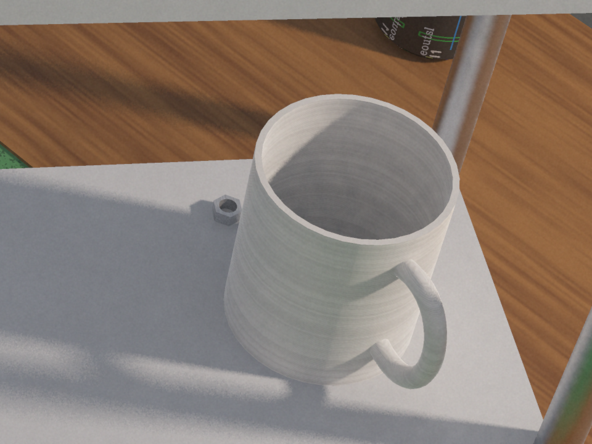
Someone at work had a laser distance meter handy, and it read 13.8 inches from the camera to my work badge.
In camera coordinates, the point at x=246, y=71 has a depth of 40.9 inches.
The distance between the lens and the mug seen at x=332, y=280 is 32.9 inches.
